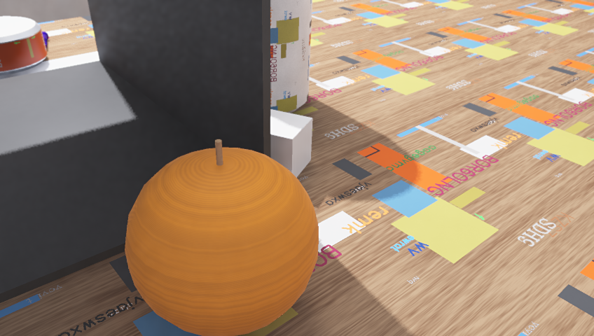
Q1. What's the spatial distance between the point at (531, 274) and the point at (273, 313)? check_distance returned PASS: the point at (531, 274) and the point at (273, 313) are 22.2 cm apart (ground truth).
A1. 22.2 cm

